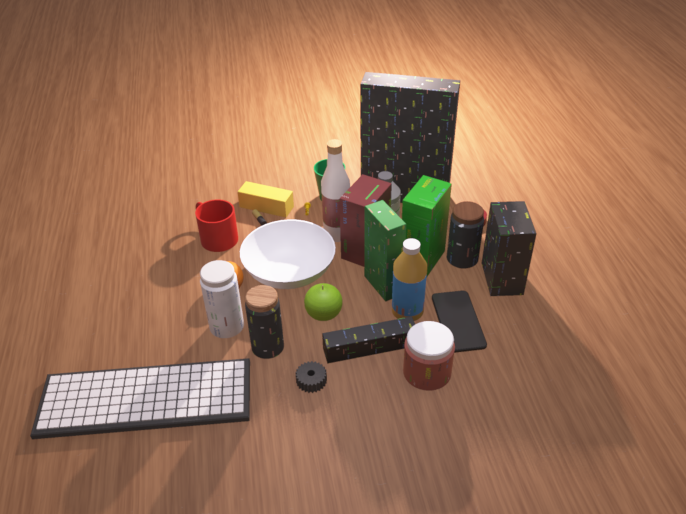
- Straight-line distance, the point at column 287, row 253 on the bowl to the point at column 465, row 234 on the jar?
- 14.7 inches
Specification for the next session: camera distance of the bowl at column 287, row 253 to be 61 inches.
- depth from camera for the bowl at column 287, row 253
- 59.7 inches
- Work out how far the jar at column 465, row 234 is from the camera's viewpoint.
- 55.7 inches
